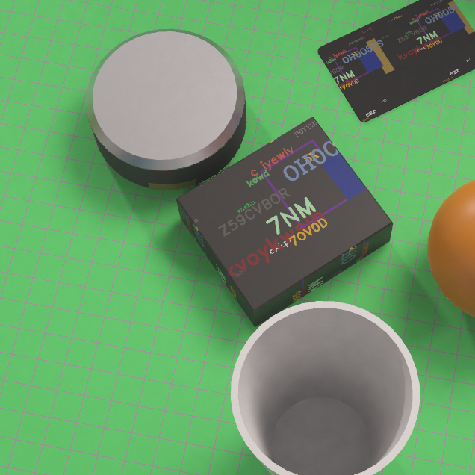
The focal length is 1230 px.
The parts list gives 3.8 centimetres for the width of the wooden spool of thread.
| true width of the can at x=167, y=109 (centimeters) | 8.3 |
